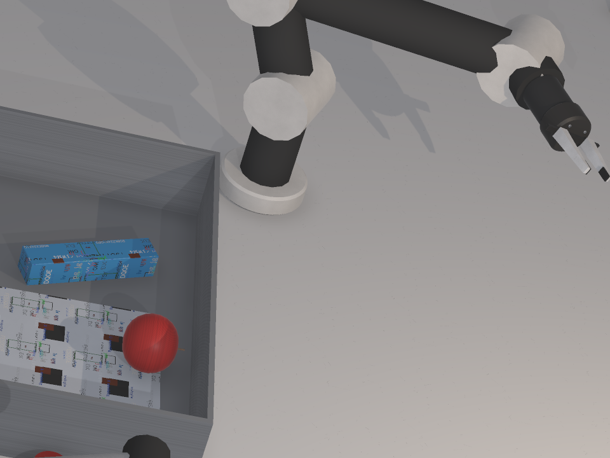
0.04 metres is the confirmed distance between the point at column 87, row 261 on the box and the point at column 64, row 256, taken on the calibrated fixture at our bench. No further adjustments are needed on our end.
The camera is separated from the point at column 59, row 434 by 3.56 metres.
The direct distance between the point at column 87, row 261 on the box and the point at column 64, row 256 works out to 0.04 metres.
